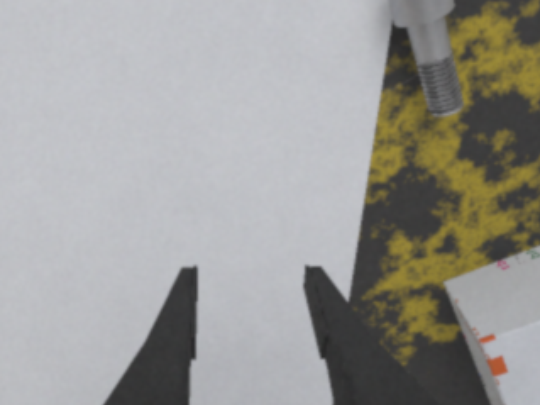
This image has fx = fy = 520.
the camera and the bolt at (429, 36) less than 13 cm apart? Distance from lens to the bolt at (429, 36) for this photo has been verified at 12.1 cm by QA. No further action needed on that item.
Yes
